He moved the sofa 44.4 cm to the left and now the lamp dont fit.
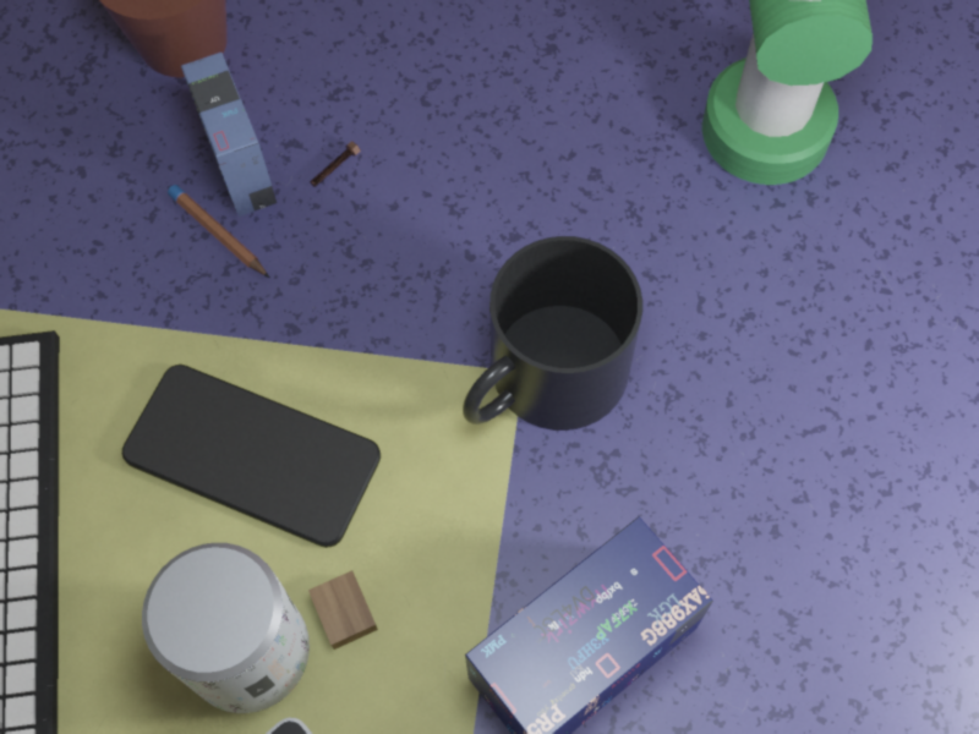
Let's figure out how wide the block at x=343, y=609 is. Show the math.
Distance from the camera ≈ 77.7 cm
Edges: (321, 619), (365, 600)
Span in pixels = √((365 − 321)² + (619 − 600)²) = 48 px
Focal length ≈ 1310 px
Actual span = distance from the camera × span in pixels ÷ focal length = 77.7 × 48 ÷ 1310 = 2.8 cm
